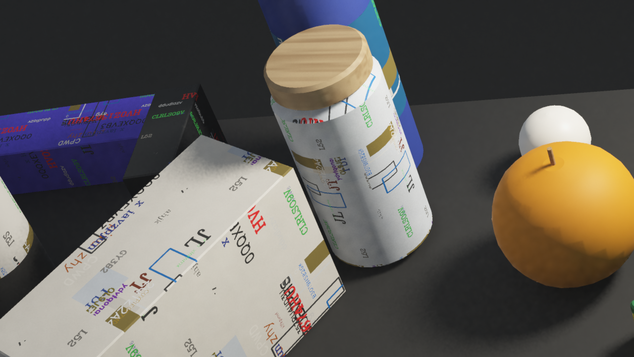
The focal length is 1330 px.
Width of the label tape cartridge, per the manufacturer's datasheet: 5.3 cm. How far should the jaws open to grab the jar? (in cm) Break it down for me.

Distance from the camera ~ 69.8 cm
Edges: (296, 164), (401, 128)
Apparent size = sqrt((401 - 296)**2 + (164 - 128)**2) = 111 px
Physical size = distance from the camera * apparent size / focal length = 69.8 * 111 / 1330 = 5.8 cm
